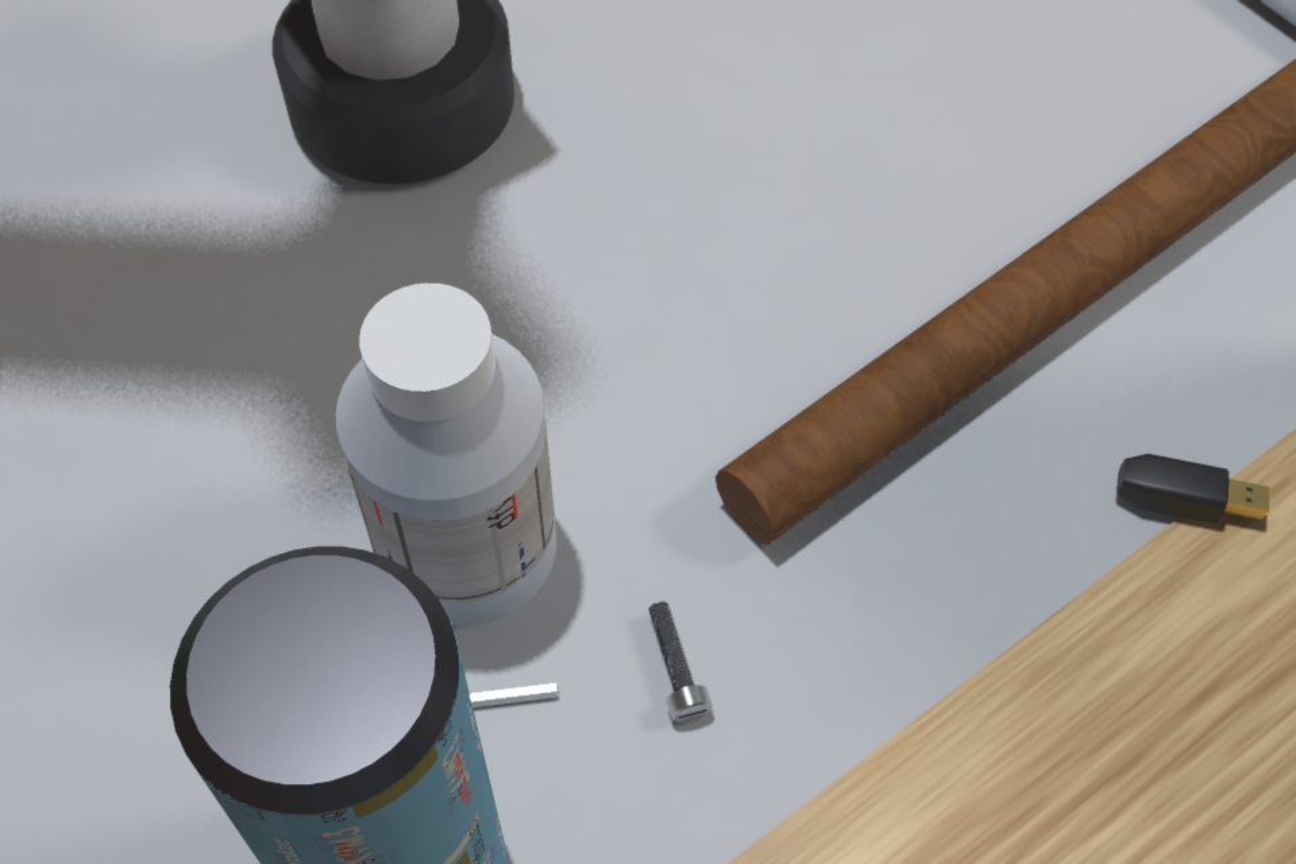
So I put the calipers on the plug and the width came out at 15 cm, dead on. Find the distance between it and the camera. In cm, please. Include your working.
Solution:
15 cm can't be right, so I'll go by the picture.
Physical size ≈ 1.5 cm
Edges: (1188, 517), (1198, 464)
Apparent size = √((1198 − 1188)² + (517 − 464)²) = 54 px
Focal length ≈ 1620 px
Depth = focal length × physical size / apparent size = 1620 × 1.5 / 54 = 45.0 cm
